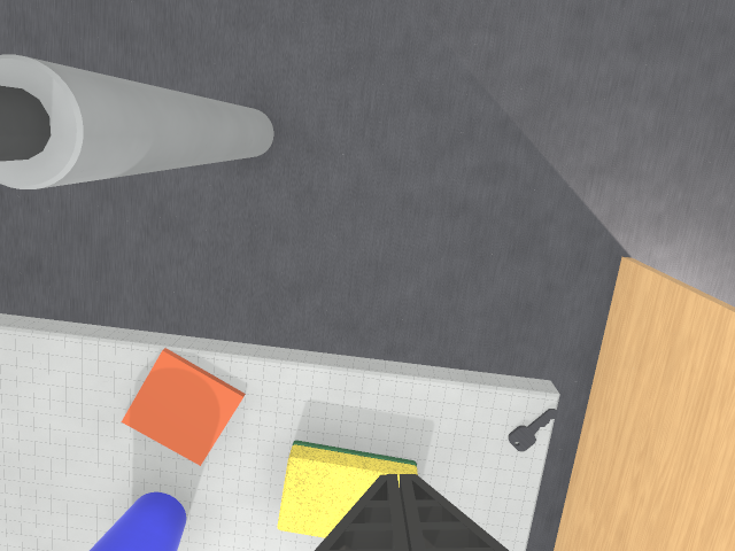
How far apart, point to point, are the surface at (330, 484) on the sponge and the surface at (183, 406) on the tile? 13.1 centimeters.
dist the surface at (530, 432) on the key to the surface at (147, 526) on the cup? 30.3 centimeters.
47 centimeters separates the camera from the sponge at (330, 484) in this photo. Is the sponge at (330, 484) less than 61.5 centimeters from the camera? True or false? True.
